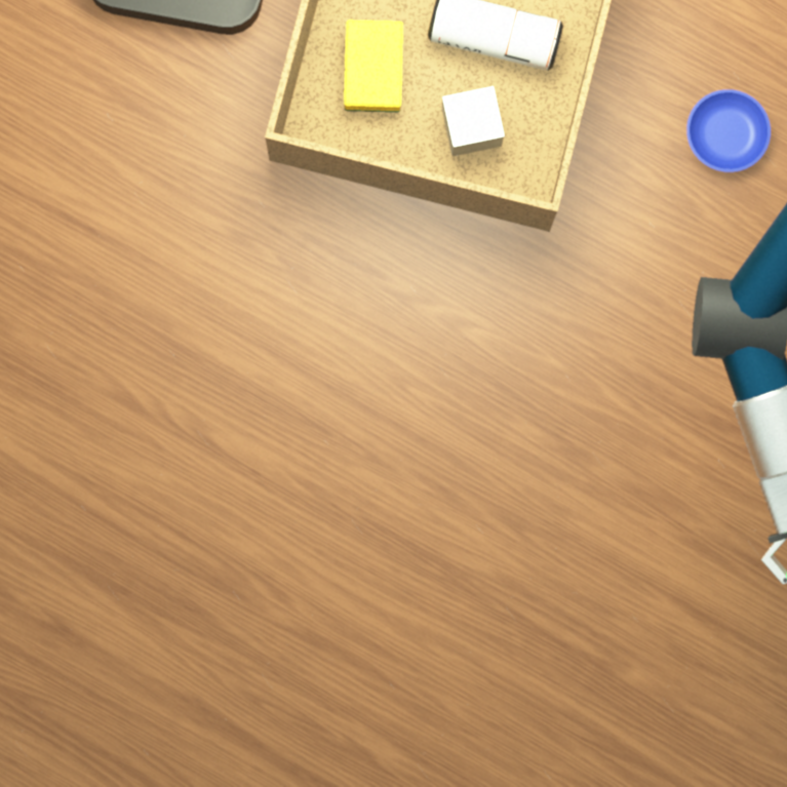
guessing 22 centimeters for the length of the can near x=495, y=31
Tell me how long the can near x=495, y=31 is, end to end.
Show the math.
Depth ~ 286.3 cm
Opposite edges: (432, 15), (557, 46)
Size in the image = sqrt((557 - 432)**2 + (46 - 15)**2) = 129 px
Focal length ~ 2790 px
Real size = depth * size in the image / focal length = 286.3 * 129 / 2790 = 13.2 cm
